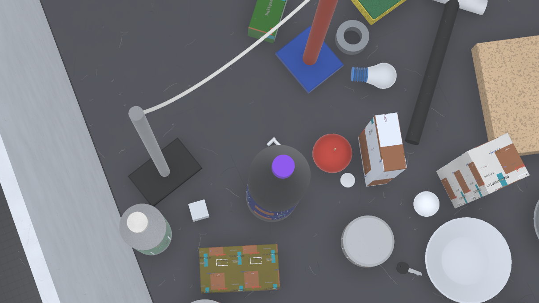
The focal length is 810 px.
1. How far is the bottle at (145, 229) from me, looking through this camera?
117 centimeters
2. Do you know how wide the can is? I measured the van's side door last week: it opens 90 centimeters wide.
8.7 centimeters
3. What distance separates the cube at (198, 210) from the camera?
135.3 centimeters
